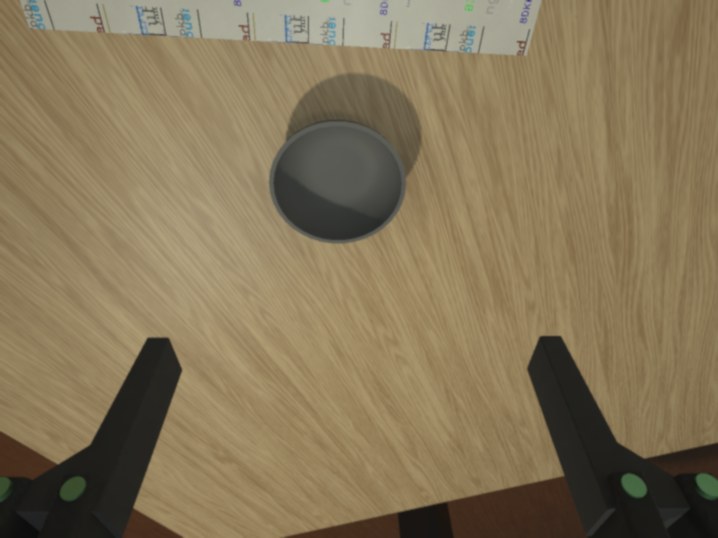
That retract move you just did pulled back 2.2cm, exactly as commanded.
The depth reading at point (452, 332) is 44.1cm.
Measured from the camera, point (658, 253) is 38.9cm away.
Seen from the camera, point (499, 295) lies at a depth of 41.3cm.
